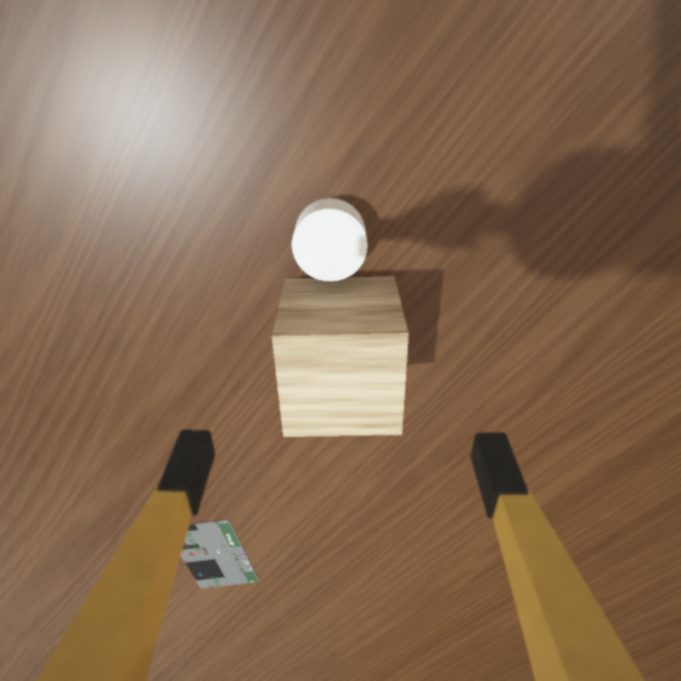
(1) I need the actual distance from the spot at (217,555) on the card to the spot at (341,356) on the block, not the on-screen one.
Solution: about 26.8 cm
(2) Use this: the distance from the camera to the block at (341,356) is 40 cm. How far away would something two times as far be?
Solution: 80 cm
